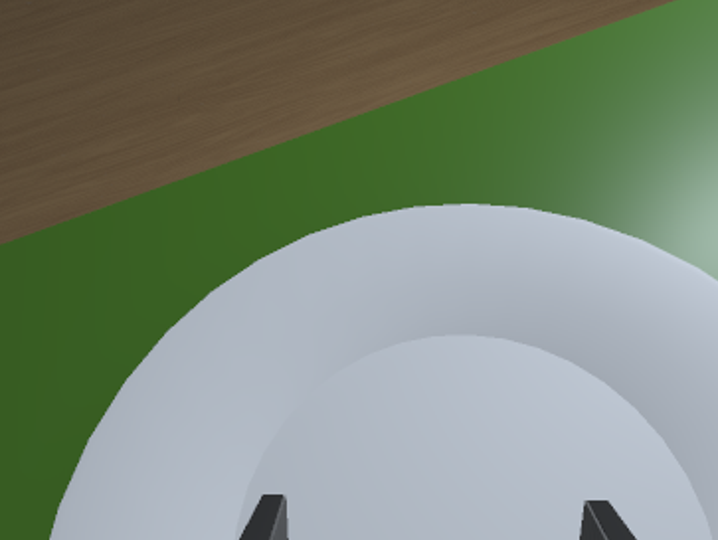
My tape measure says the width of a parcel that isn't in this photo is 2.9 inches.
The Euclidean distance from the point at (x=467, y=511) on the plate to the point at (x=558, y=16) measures 64.4 inches.
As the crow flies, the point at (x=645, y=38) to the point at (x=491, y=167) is 4.8 inches.
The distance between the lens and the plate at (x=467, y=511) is 6.6 inches.
